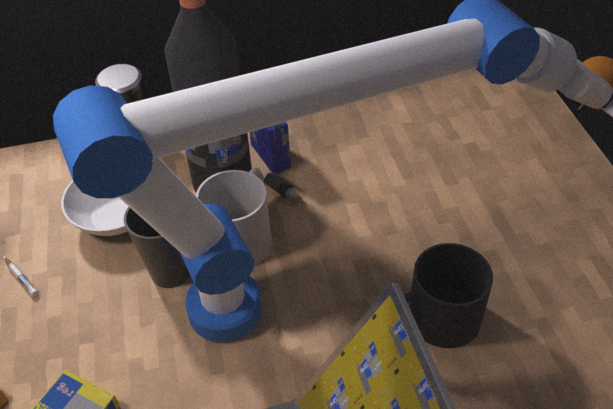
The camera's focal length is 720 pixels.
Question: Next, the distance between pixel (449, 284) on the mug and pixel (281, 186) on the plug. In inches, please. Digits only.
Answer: 10.8

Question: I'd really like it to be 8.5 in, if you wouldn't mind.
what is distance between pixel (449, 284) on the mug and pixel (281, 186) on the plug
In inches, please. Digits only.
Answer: 10.8

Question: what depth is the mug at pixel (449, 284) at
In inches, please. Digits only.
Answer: 35.2

